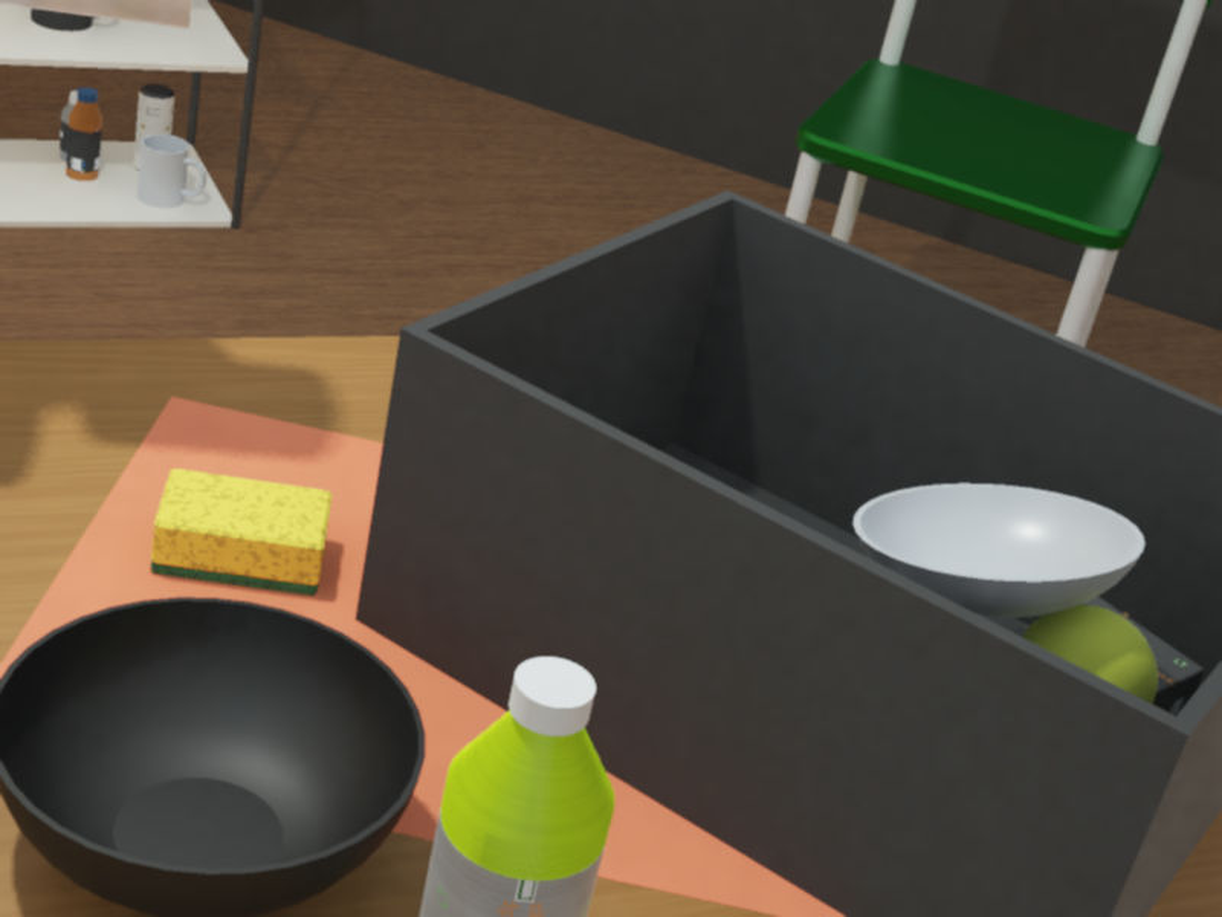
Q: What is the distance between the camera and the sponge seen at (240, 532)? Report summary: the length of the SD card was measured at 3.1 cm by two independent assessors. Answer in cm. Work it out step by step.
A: Physical span ≈ 8.5 cm
Edge pixels: (156, 520), (324, 544)
Span in pixels = sqrt((324 - 156)^2 + (544 - 520)^2) = 170 px
Focal length ≈ 1980 px
Depth = focal length * physical span / span in pixels = 1980 * 8.5 / 170 = 99.0 cm
